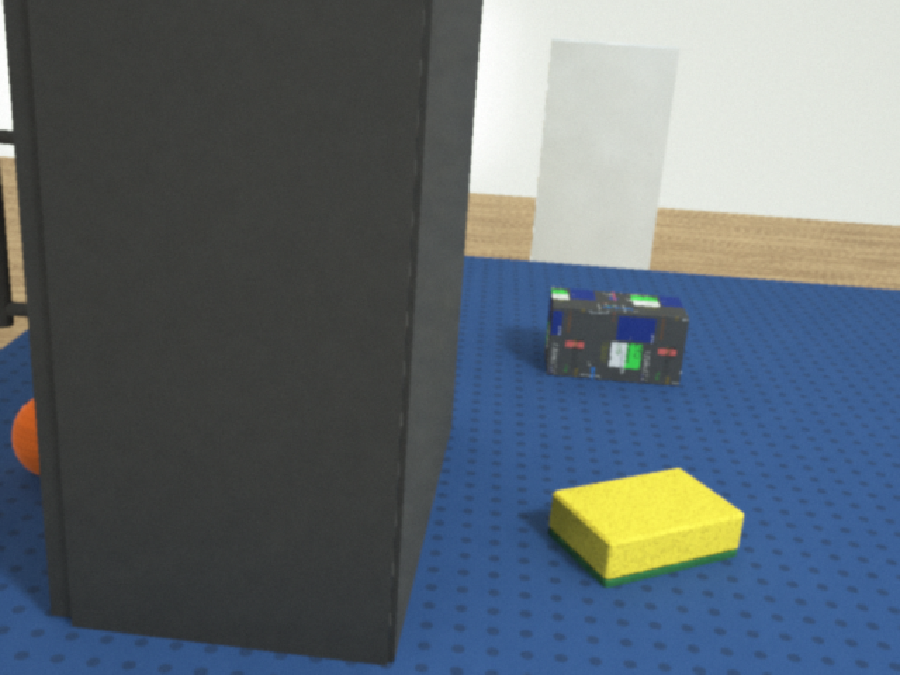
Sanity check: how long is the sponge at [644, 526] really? ~12.6 cm
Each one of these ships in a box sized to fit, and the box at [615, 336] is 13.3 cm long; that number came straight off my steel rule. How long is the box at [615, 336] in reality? 13.3 cm
